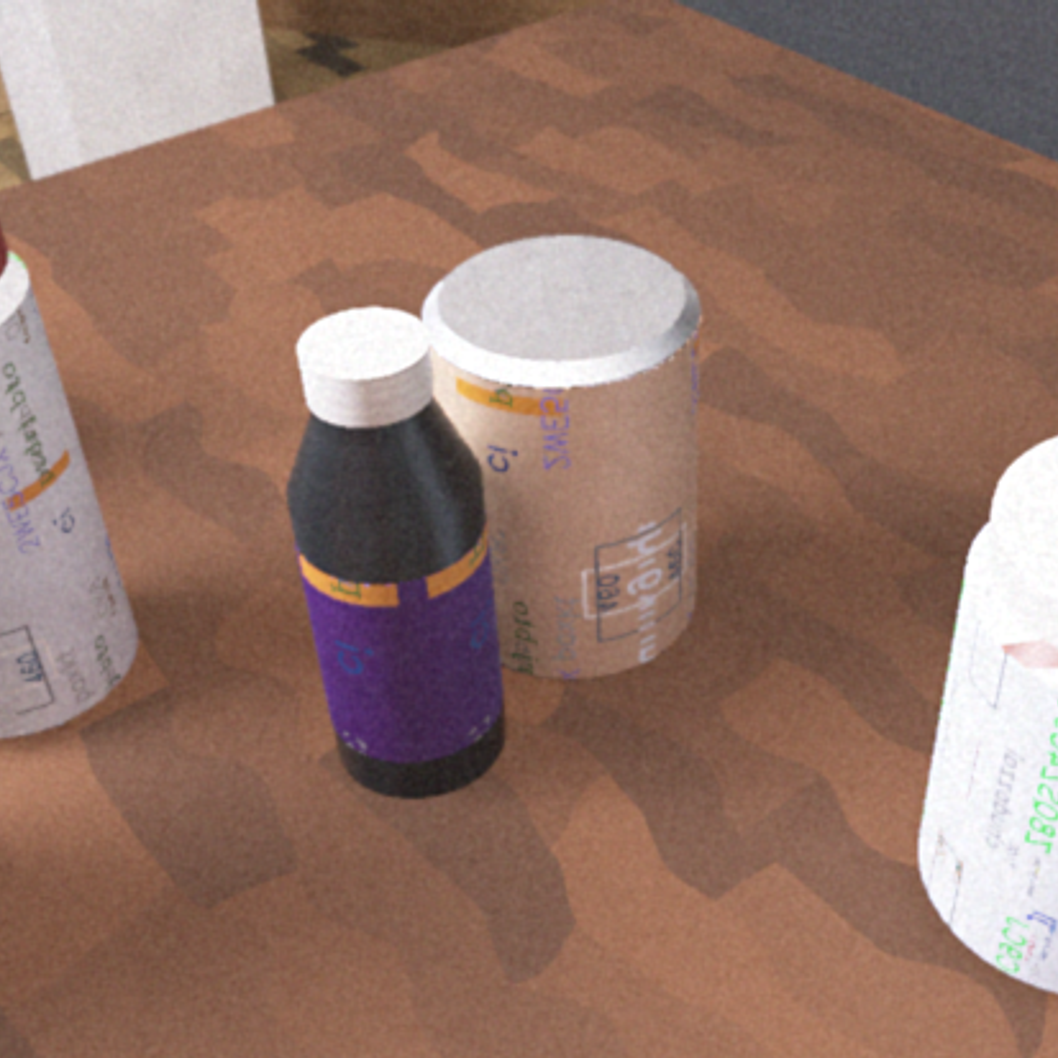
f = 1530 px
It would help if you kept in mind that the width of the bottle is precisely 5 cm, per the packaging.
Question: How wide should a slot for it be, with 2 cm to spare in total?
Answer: 7 cm

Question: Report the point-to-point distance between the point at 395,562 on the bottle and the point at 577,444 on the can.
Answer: 6 cm

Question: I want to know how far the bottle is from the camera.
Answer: 39 cm

